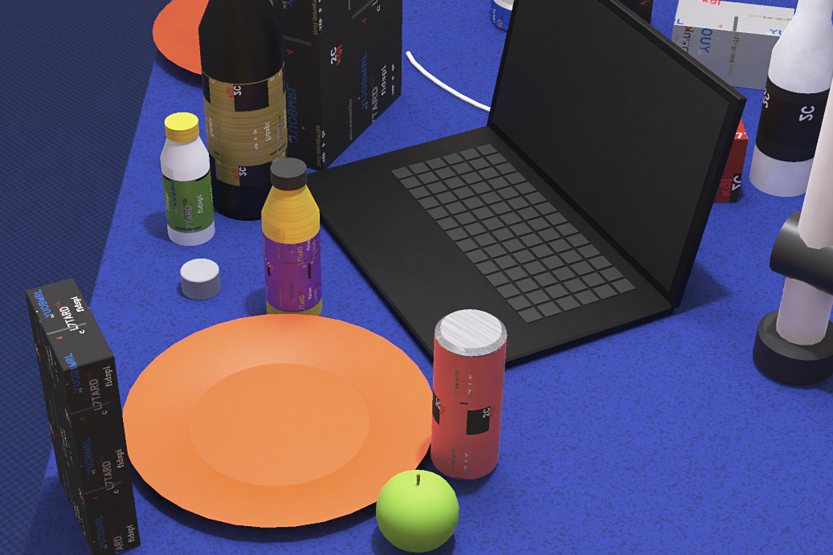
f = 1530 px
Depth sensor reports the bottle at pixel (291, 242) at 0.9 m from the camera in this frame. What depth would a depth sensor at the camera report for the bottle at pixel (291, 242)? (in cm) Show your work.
Depth = 90.0 cm, as given
There's nothing to calculate: the depth is 90.0 cm.
